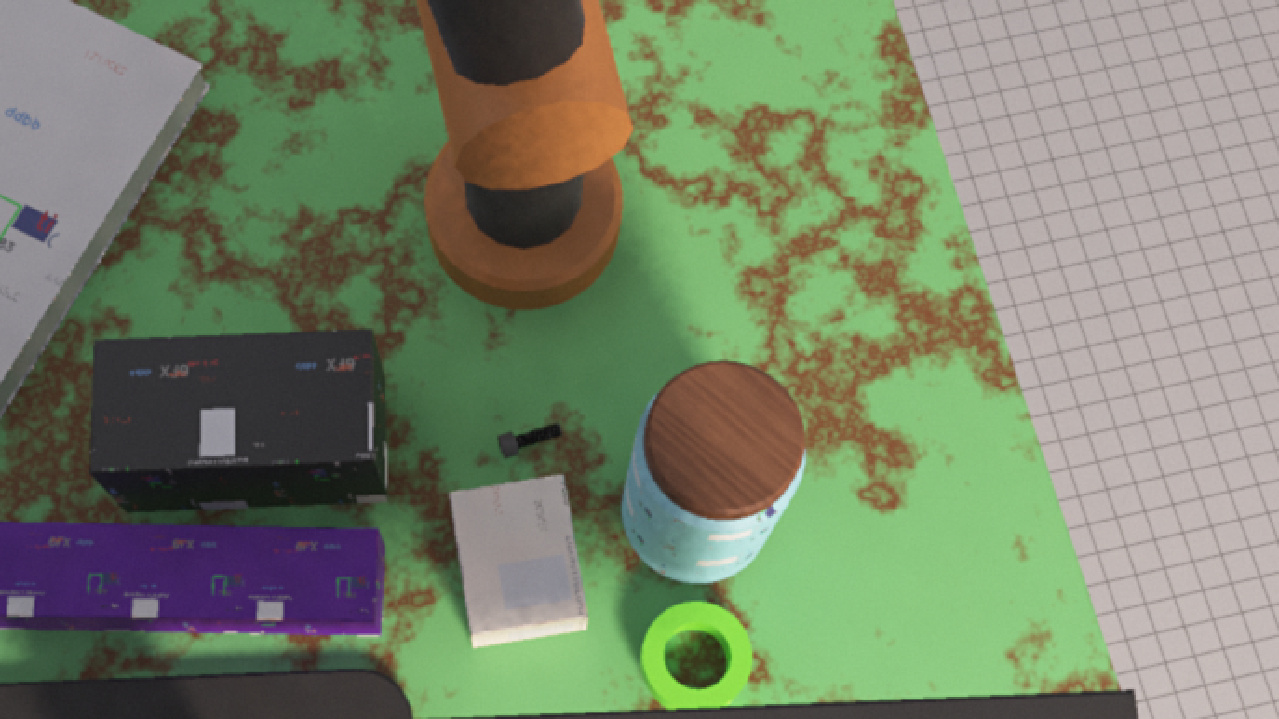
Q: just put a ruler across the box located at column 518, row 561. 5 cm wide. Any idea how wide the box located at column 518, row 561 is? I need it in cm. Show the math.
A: Physical size ≈ 5.0 cm (given)
No estimate is needed, so the answer is 5.0 cm.
